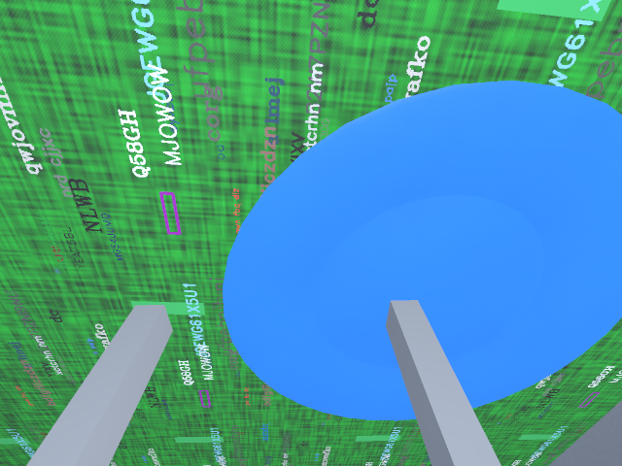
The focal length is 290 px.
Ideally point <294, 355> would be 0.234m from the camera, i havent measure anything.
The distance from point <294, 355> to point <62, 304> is 0.154m.
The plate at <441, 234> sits 0.166m from the camera.
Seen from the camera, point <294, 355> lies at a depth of 0.206m.
